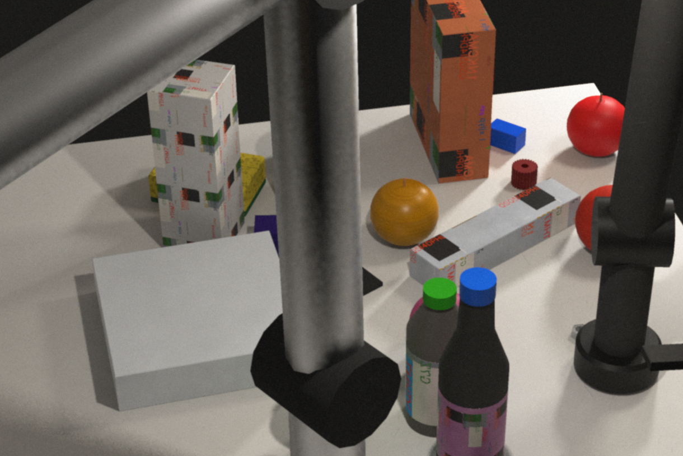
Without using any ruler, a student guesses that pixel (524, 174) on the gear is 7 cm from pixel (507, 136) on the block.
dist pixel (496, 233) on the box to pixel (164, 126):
36 cm
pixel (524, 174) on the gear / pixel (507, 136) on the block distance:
8 cm
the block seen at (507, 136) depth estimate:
182 cm
